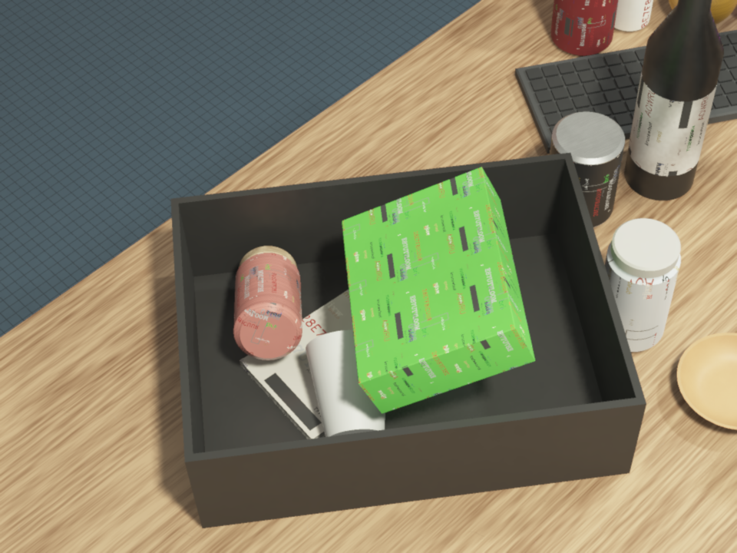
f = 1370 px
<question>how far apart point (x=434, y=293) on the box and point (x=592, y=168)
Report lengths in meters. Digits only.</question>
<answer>0.27</answer>
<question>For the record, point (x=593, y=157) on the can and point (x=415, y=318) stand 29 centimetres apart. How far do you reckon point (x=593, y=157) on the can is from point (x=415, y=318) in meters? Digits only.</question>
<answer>0.29</answer>
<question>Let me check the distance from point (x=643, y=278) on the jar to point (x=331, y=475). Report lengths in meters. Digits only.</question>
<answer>0.34</answer>
